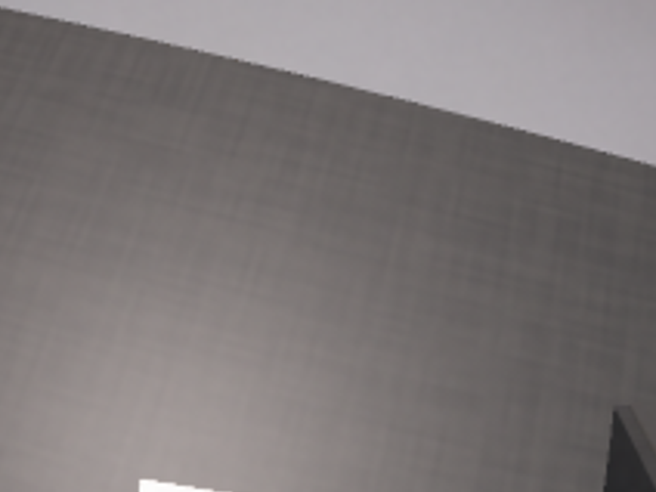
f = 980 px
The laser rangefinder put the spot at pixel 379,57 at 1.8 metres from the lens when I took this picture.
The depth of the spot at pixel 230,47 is 1.776 metres.
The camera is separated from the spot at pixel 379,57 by 1.8 metres.
